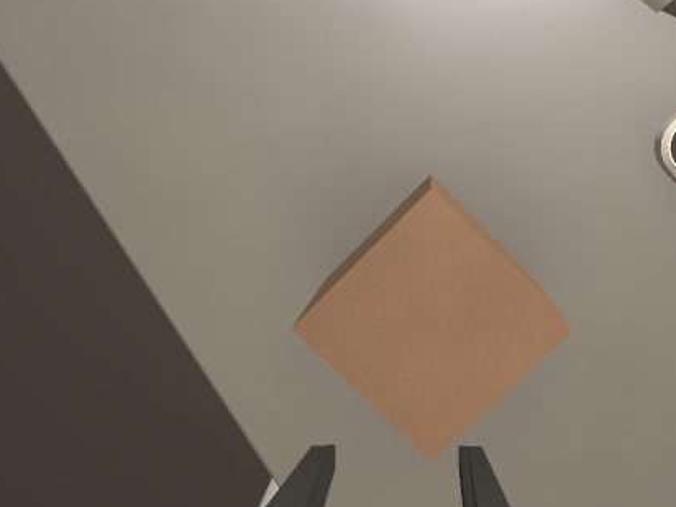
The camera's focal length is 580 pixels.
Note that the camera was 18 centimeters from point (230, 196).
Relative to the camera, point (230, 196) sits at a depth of 18 centimeters.
